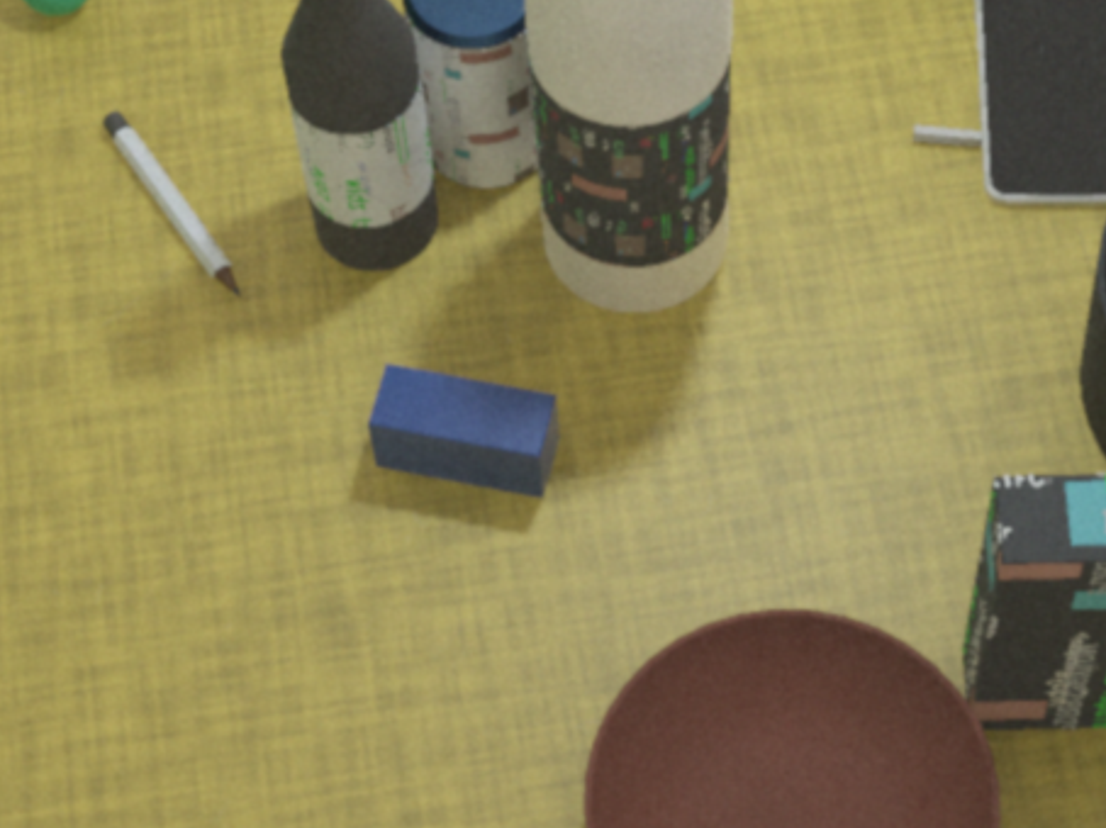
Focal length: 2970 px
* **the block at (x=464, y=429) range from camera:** 4.3 feet
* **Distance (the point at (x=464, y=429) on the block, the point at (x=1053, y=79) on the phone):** 1.2 feet
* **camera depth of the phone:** 4.8 feet
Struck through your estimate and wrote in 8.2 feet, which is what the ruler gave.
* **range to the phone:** 8.2 feet
